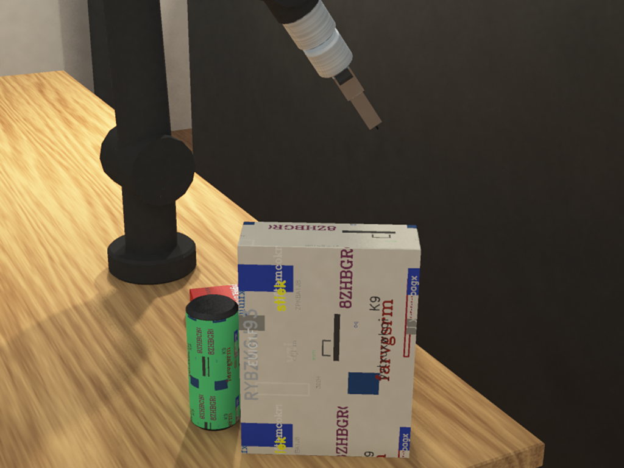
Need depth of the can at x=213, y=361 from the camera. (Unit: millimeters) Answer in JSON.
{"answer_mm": 972}

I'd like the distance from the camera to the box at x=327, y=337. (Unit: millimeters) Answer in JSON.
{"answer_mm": 918}

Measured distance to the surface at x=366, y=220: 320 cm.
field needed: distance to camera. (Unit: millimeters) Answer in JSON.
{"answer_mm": 3200}

